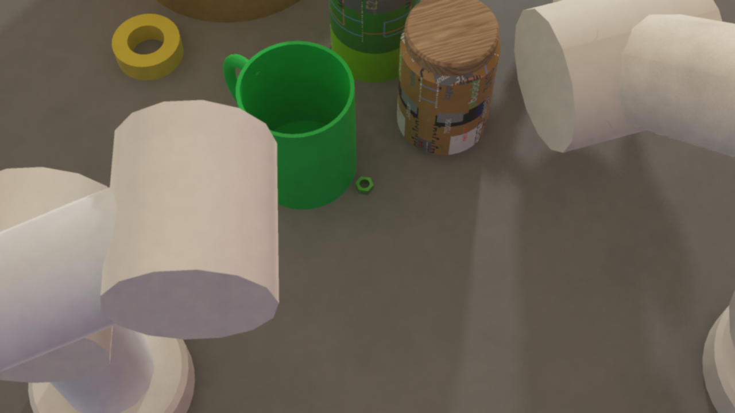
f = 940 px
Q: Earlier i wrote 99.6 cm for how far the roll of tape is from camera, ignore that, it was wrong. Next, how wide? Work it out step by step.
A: Distance ≈ 81.2 cm
Opposite edges: (116, 57), (179, 36)
Size in the image = √((179 − 116)² + (57 − 36)²) = 66 px
Physical size = distance × size in the image / focal length = 81.2 × 66 / 940 = 5.7 cm
